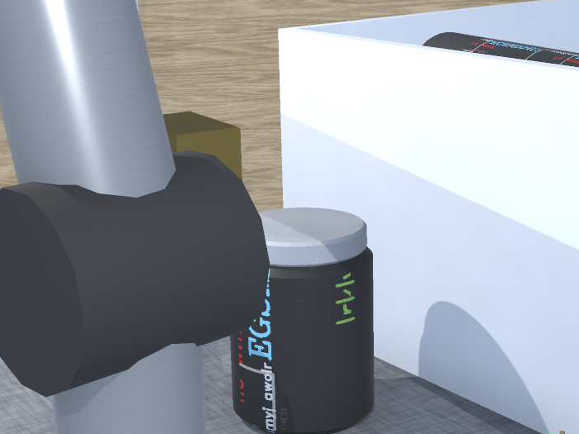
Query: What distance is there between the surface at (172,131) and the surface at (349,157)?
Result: My estimate is 1785 mm.
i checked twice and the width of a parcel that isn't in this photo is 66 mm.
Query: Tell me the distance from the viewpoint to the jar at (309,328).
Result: Looks like 717 mm.
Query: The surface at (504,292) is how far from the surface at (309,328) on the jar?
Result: Somewhere around 122 mm.
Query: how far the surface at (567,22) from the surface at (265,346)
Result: Somewhere around 475 mm.
